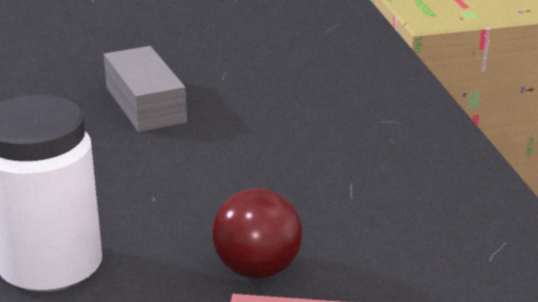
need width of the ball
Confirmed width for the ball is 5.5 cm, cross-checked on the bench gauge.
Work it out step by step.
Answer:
Actual span = 5.5 cm (from the question)
No estimate is needed, so the answer is 5.5 cm.
